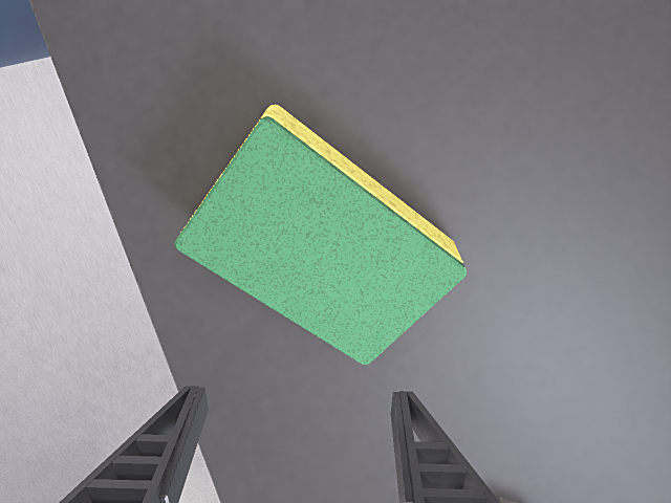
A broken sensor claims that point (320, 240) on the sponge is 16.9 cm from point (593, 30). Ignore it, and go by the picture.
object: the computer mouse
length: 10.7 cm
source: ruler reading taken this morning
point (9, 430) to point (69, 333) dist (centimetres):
46.3
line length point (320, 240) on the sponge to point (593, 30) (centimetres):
12.8
